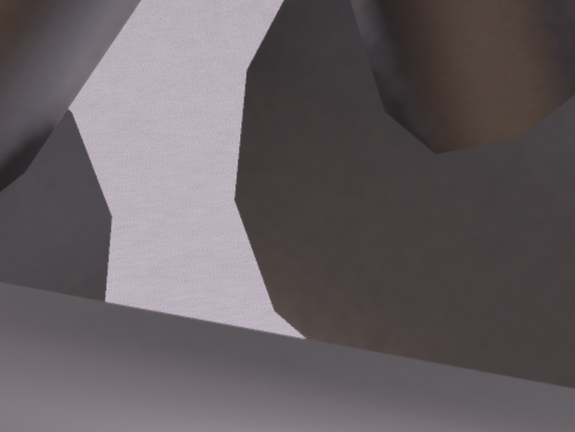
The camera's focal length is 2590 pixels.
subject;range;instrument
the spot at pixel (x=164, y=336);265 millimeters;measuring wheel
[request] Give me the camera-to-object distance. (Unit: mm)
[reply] 265 millimeters
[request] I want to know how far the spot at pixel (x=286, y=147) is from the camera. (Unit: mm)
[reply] about 519 millimeters
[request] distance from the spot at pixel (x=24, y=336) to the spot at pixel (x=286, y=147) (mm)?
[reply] about 263 millimeters
